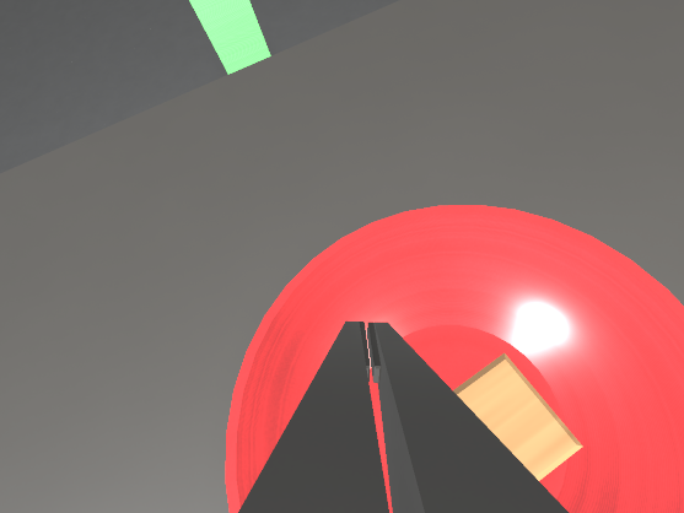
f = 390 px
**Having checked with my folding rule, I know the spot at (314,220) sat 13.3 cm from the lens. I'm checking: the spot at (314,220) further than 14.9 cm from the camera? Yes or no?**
No

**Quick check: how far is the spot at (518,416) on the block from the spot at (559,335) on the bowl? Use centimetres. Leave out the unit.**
3.4

